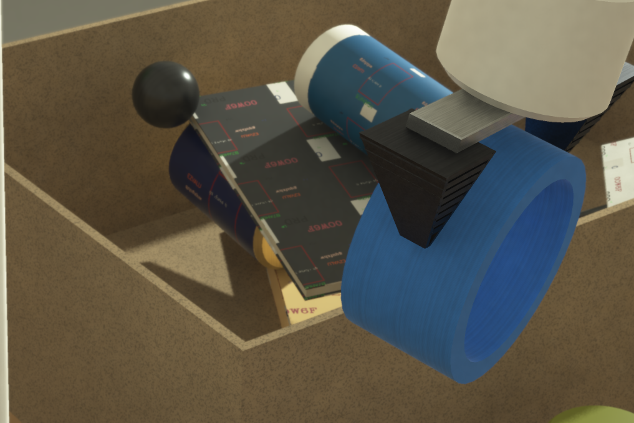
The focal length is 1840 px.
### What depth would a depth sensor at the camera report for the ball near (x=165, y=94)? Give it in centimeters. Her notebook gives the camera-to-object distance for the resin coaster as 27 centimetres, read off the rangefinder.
124.2 centimetres

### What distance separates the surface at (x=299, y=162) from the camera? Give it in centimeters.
123.2 centimetres

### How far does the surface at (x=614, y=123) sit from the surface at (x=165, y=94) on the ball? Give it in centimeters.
43.7 centimetres

